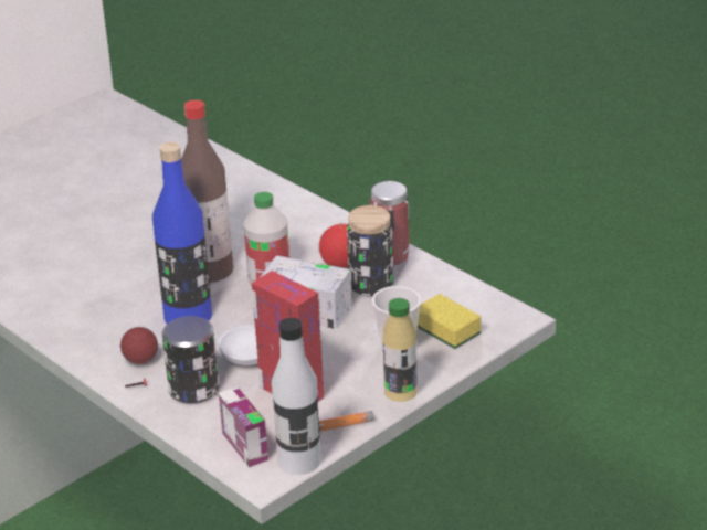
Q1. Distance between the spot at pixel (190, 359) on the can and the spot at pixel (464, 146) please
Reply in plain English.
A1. Straight-line distance, the spot at pixel (190, 359) on the can to the spot at pixel (464, 146): 2.55 m.

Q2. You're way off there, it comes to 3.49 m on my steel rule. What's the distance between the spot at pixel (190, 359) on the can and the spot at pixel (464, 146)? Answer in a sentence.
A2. The Euclidean distance from the spot at pixel (190, 359) on the can to the spot at pixel (464, 146) measures 3.49 m.

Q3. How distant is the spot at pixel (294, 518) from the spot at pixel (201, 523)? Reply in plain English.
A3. Straight-line distance, the spot at pixel (201, 523) to the spot at pixel (294, 518): 0.27 m.

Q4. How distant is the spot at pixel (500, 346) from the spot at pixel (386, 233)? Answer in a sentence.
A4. Measured in 3D, the distance from the spot at pixel (386, 233) to the spot at pixel (500, 346) is 0.34 m.

